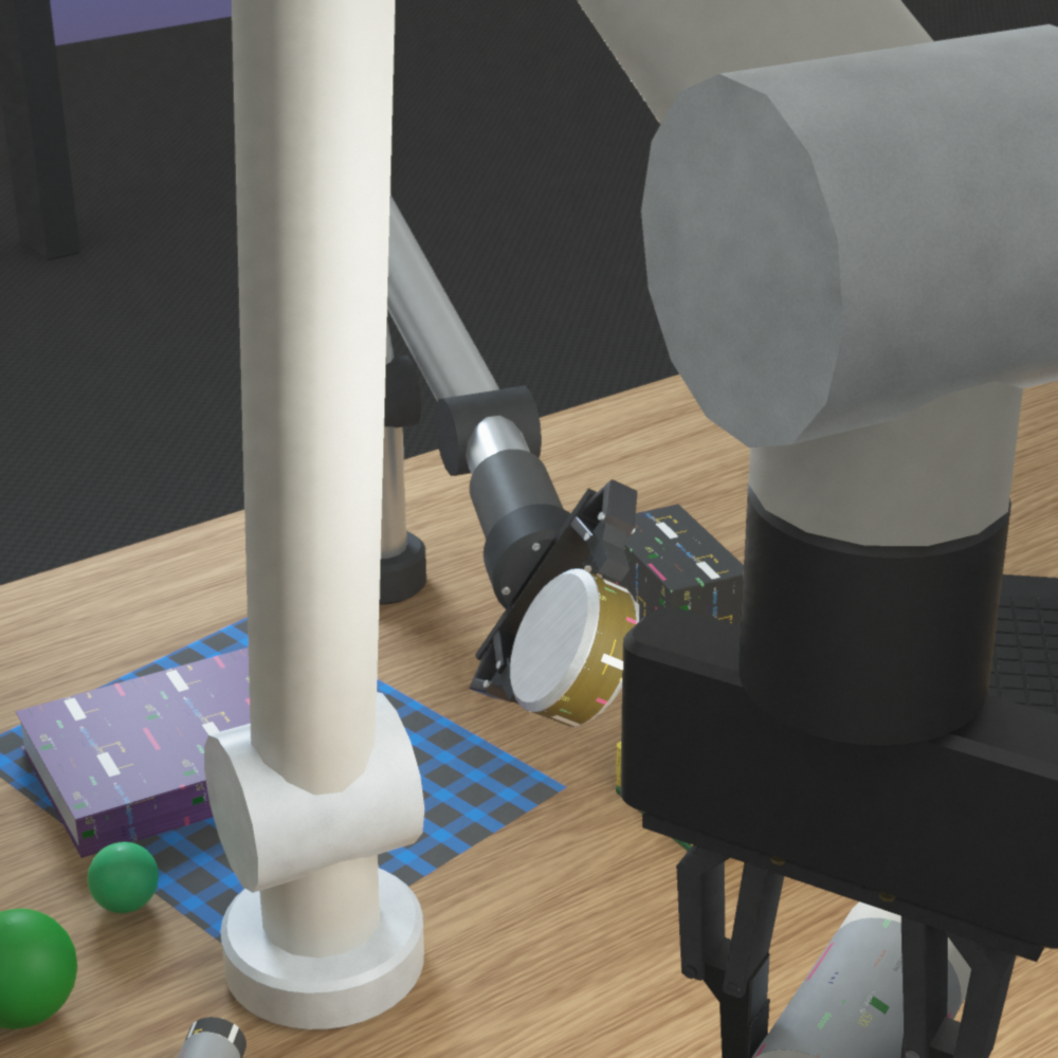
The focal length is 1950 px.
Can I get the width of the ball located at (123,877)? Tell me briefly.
The ball located at (123,877) has a width of 1.6 inches.
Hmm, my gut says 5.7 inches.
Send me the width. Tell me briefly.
Edge to edge, the ball located at (123,877) spans 1.6 inches.
